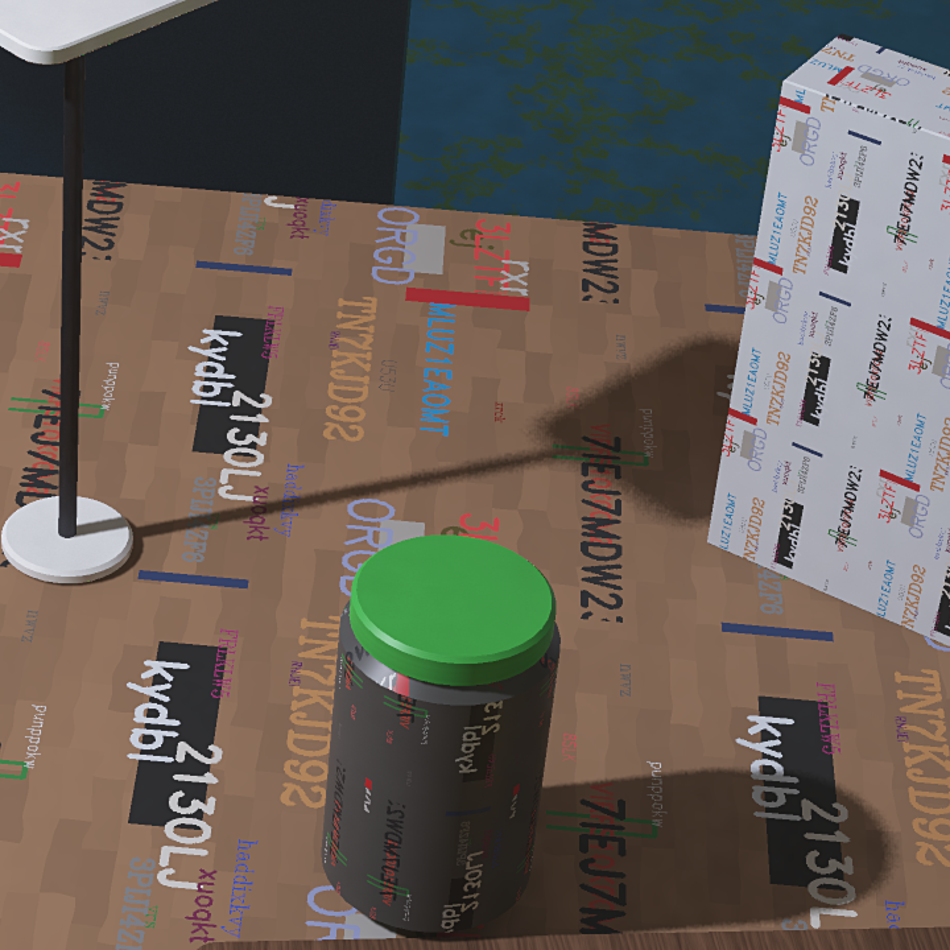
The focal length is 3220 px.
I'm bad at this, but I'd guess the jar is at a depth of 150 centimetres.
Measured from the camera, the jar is 126 centimetres away.
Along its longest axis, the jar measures 16 centimetres.
